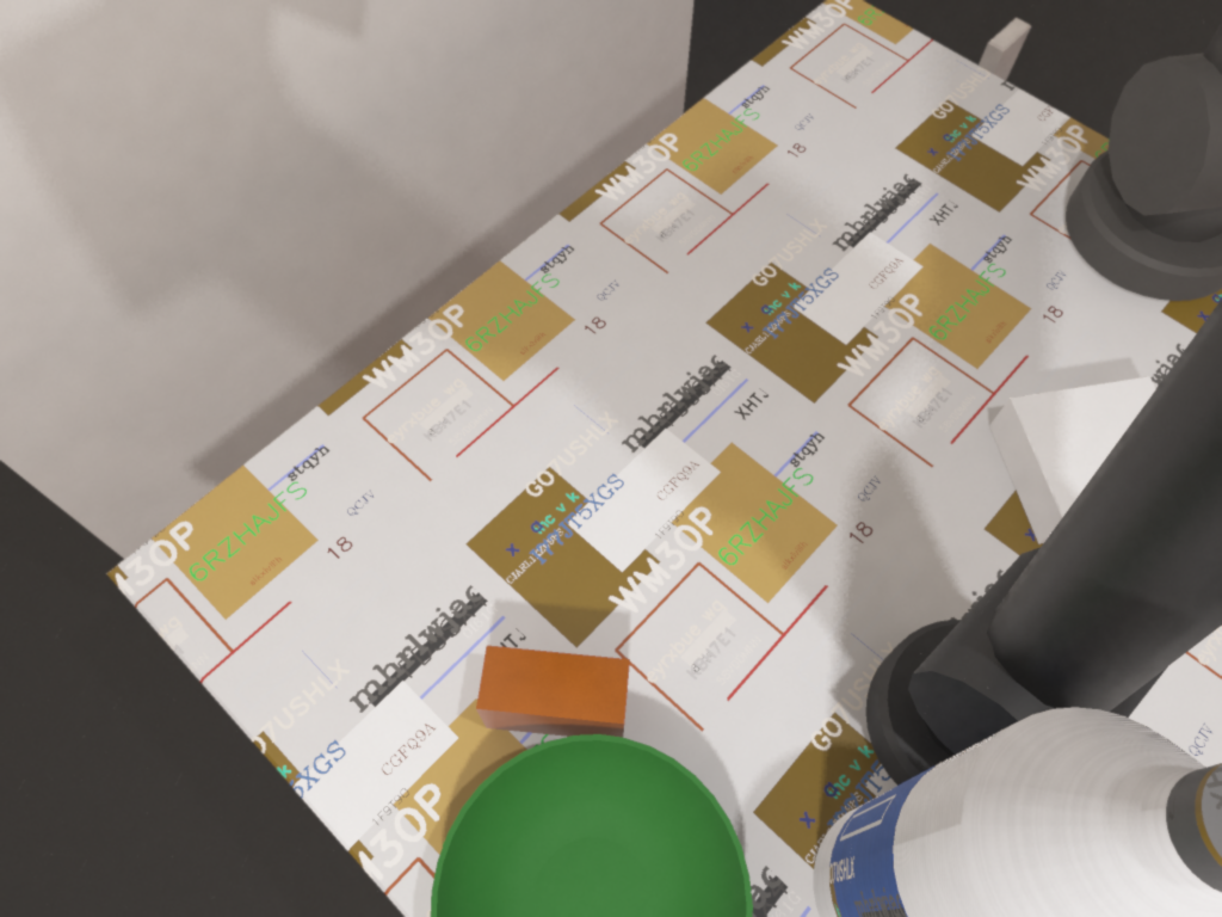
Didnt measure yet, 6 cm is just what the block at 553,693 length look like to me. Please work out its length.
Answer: 7.7 cm
